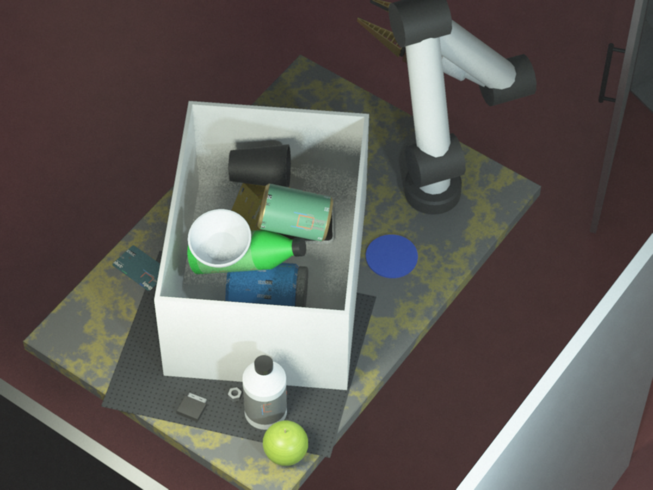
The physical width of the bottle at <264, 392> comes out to 0.2 ft.
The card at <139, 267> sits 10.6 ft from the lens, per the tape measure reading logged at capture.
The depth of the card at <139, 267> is 10.6 ft.
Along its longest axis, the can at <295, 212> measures 0.4 ft.
